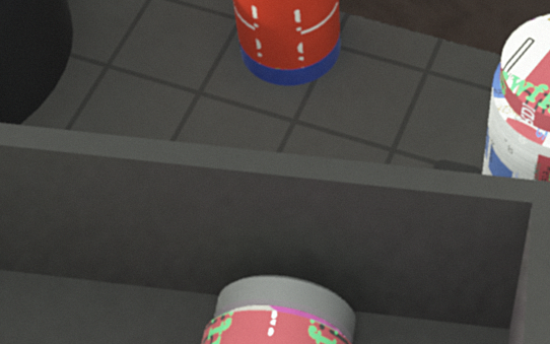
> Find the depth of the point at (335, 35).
About 69.8 cm
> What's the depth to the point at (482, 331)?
About 61.3 cm
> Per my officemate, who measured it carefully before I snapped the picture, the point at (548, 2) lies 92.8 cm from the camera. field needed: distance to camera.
92.8 cm
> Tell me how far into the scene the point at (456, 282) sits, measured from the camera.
About 58.2 cm
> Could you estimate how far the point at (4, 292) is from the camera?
About 64.5 cm
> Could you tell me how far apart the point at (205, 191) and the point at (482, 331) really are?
About 16.1 cm
